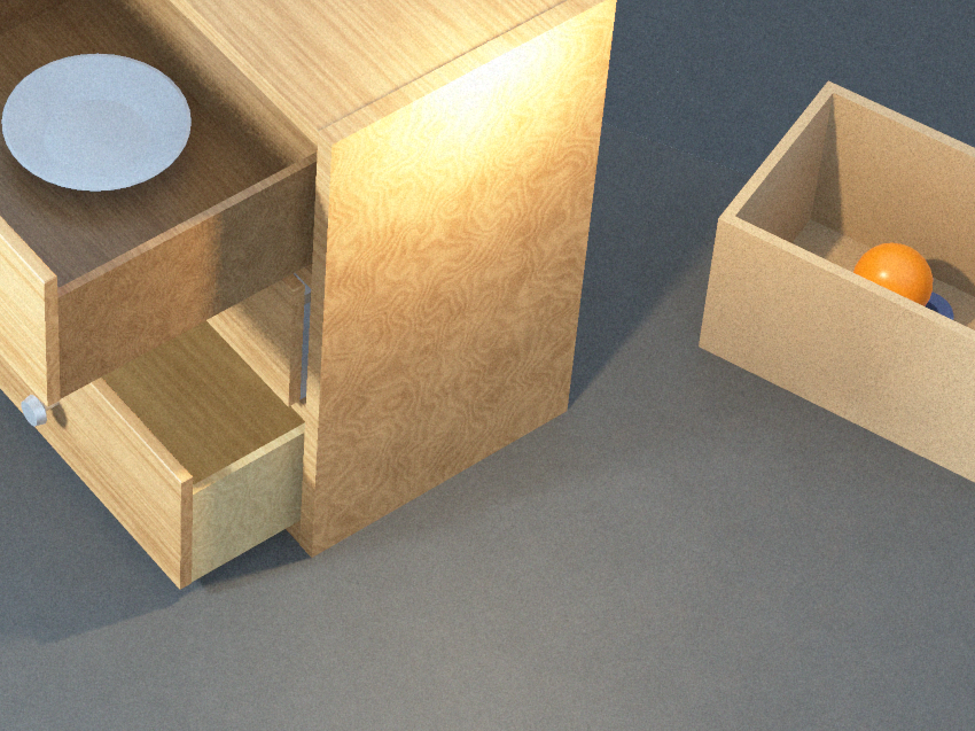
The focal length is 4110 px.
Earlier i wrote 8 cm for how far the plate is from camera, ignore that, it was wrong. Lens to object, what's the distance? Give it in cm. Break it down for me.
True span ≈ 15.3 cm
Endpoints: (2, 122), (190, 122)
Span in pixels = 190 - 2 = 188 px
Depth = focal length · true span / span in pixels = 4110 · 15.3 / 188 = 334.5 cm
